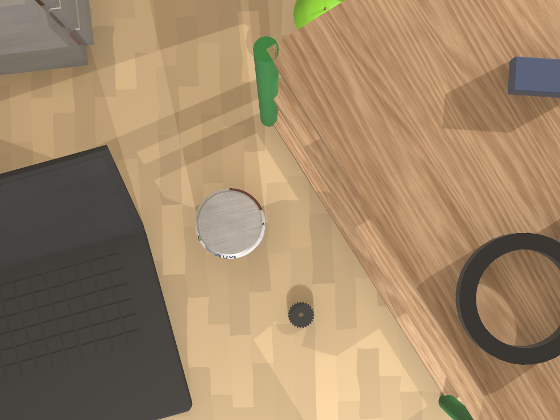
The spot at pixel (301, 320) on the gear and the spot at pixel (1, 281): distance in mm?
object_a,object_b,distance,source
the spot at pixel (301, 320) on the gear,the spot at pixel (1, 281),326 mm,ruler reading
326
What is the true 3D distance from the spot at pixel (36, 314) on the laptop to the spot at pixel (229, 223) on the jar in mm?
257
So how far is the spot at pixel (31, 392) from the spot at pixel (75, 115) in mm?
304
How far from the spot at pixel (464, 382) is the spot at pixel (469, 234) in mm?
304
